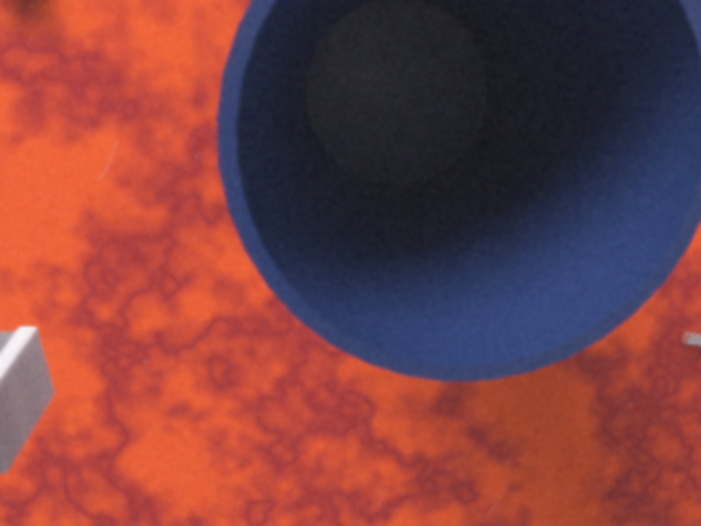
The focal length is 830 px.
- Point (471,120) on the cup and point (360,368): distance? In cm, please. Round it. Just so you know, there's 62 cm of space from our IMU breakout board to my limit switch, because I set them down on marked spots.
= 8
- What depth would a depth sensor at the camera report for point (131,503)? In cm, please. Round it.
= 27
